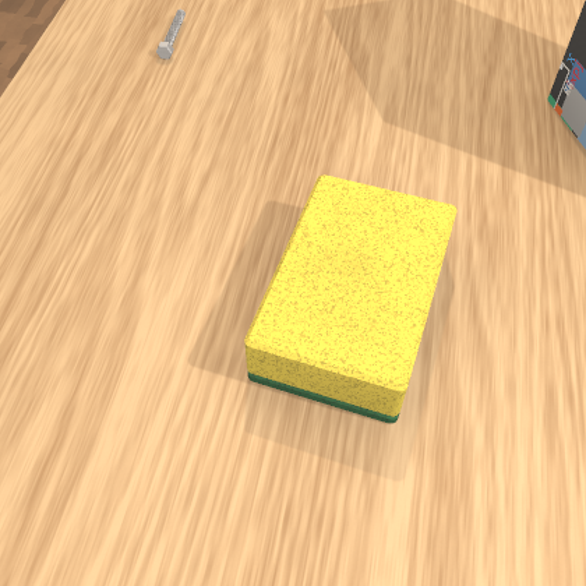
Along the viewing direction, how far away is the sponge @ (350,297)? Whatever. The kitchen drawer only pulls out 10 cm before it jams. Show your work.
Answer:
Physical size ≈ 6.6 cm
Edges: (276, 270), (425, 315)
Size in the image = √((425 - 276)² + (315 - 270)²) = 156 px
Focal length ≈ 670 px
Distance = focal length × physical size / size in the image = 670 × 6.6 / 156 = 28.3 cm
